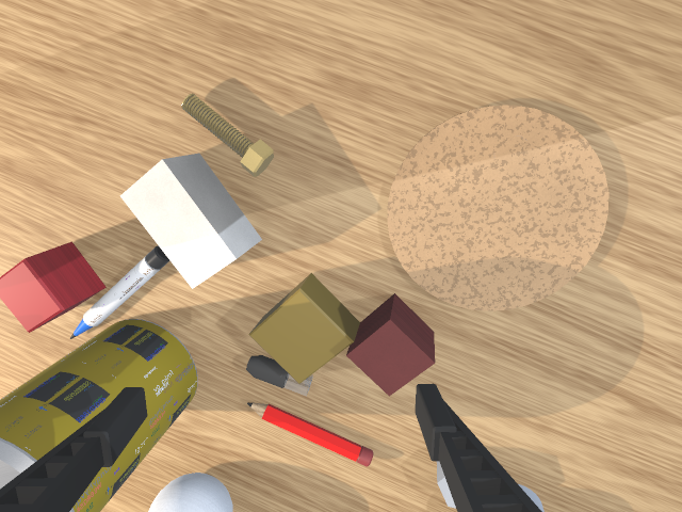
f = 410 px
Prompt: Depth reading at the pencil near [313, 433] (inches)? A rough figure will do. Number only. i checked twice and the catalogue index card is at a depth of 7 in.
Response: 10

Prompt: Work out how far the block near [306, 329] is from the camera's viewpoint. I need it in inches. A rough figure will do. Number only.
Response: 9

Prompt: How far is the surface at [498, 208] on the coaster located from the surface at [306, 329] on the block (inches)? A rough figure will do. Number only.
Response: 5

